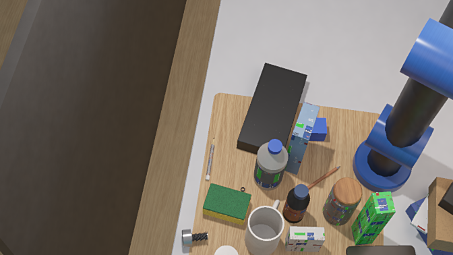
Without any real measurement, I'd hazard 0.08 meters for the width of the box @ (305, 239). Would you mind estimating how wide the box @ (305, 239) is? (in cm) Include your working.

Depth ~ 132.6 cm
Edge pixels: (285, 238), (324, 239)
Size in pixels = sqrt((324 - 285)**2 + (239 - 238)**2) = 39 px
Focal length ~ 630 px
Physical size = depth * size in pixels / focal length = 132.6 * 39 / 630 = 8.2 cm
